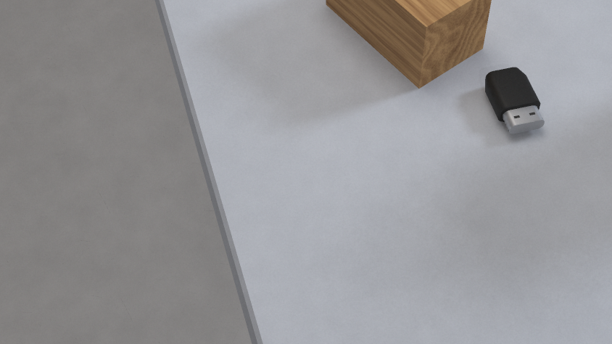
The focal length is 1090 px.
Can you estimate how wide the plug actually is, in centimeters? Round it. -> 2 cm
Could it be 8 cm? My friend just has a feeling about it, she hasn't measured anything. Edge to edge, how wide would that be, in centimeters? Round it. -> 2 cm
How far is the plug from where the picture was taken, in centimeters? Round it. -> 53 cm
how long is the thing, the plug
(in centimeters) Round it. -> 3 cm
